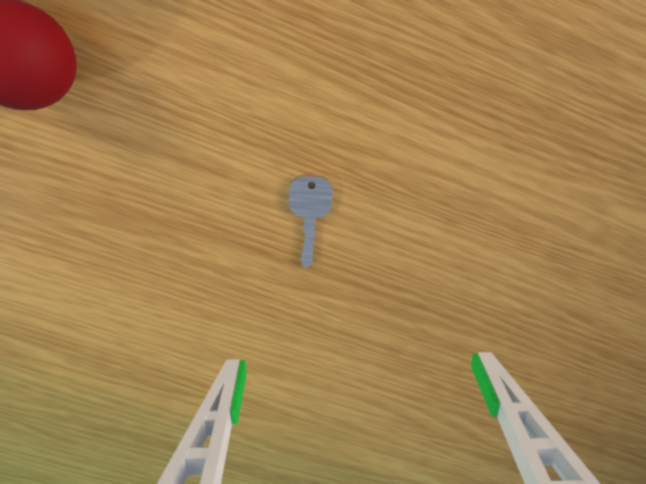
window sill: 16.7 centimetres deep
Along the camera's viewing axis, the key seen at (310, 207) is 24.6 centimetres out.
